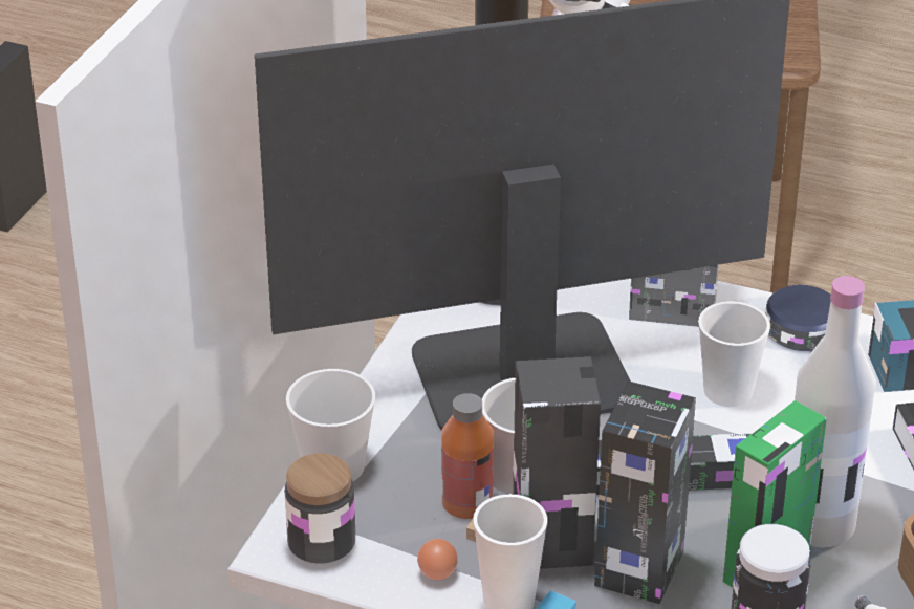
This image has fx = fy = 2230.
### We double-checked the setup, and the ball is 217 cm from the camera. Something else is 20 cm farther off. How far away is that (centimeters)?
237

